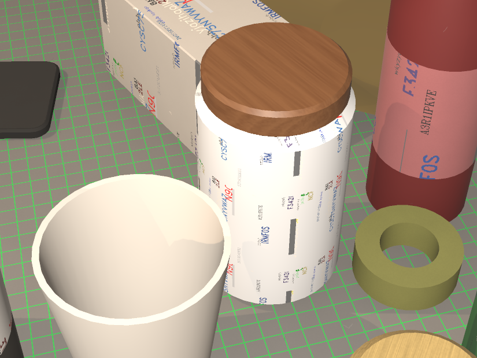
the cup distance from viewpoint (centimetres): 44.7
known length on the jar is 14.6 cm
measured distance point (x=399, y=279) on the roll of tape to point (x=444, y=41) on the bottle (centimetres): 12.6
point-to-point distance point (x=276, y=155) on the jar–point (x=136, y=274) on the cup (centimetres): 10
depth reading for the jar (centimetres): 40.4
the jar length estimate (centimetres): 14.6
